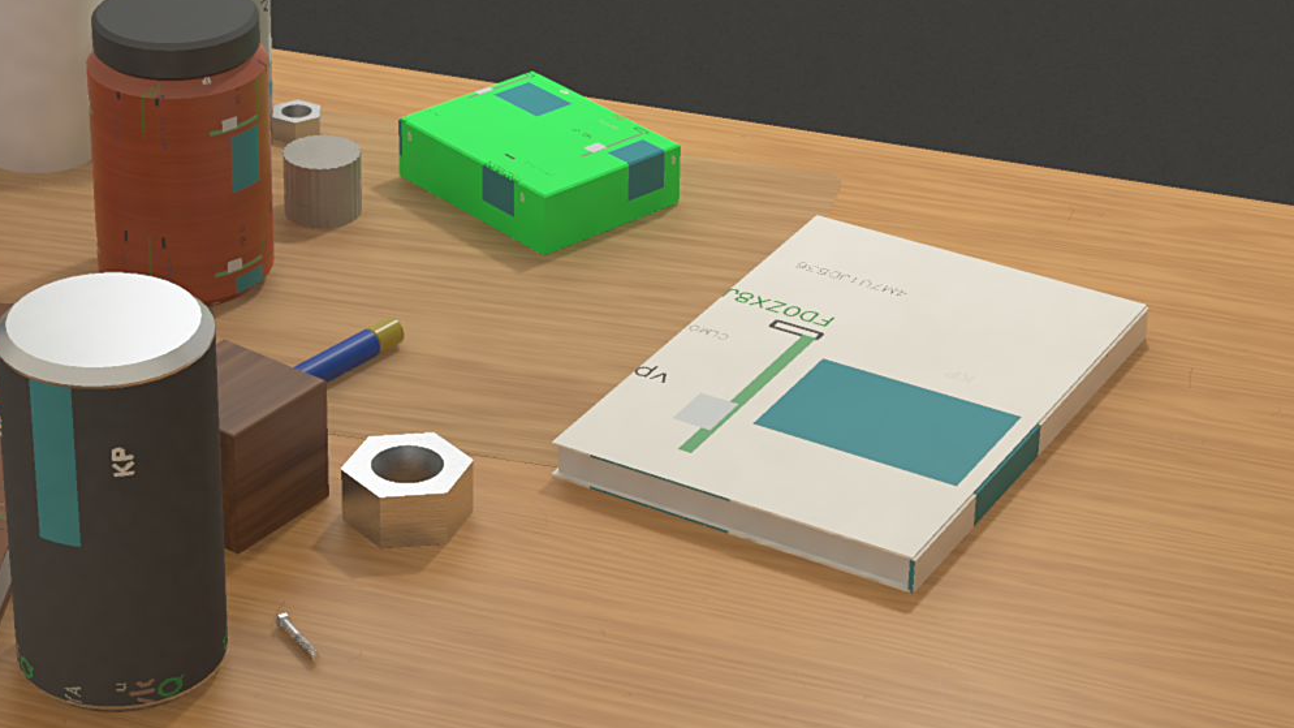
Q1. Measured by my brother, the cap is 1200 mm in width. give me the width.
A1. About 30 mm, going by the photo. Is 1200 mm a typo?

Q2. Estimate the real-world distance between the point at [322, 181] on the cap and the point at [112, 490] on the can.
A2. roughly 334 mm

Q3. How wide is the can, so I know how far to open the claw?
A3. roughly 64 mm

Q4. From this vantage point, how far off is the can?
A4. roughly 986 mm

